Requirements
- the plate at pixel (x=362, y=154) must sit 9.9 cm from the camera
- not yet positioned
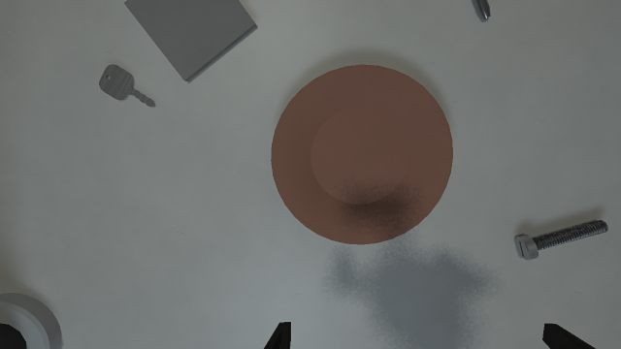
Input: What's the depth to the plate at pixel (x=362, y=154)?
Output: Around 32.9 cm
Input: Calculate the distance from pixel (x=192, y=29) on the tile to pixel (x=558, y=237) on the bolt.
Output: Around 37.7 cm
